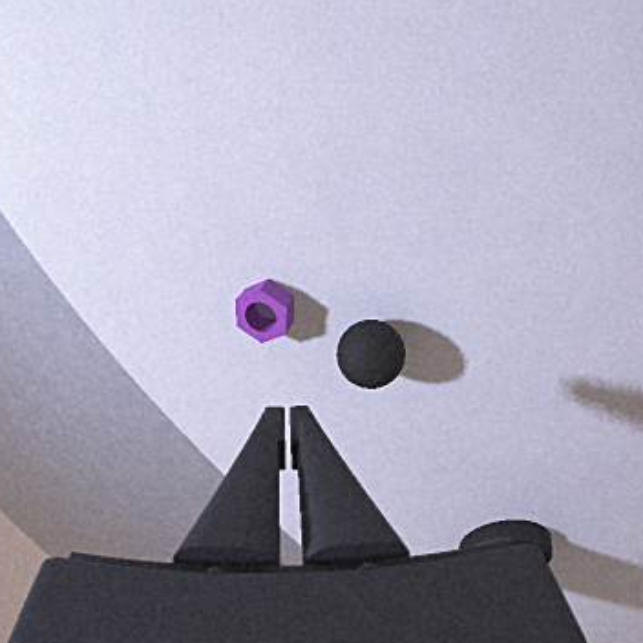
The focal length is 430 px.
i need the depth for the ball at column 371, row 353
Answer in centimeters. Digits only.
22.4
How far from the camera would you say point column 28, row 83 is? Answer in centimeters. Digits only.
21.9
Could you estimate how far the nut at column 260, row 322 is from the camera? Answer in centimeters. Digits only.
26.6
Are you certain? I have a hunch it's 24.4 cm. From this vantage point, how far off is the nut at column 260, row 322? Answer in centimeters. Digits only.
26.6
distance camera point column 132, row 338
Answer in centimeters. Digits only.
31.1
